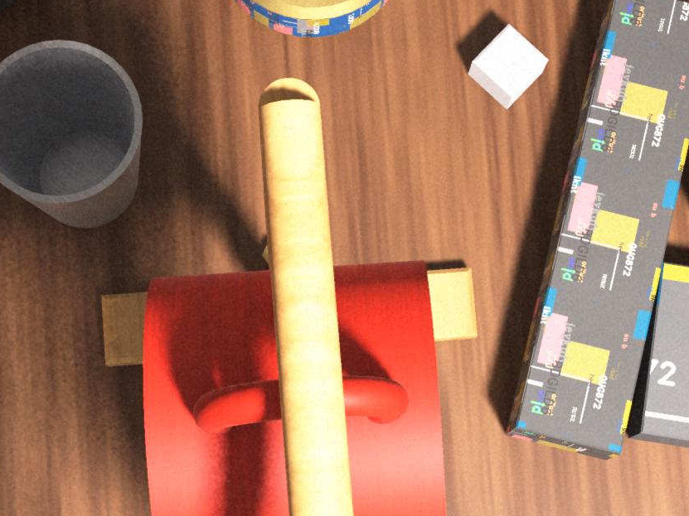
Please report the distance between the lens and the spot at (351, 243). Approx. 32 inches.
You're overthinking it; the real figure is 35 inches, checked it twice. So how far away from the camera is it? 35 inches.
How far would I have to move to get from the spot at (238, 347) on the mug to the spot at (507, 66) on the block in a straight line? Approx. 14.9 inches.
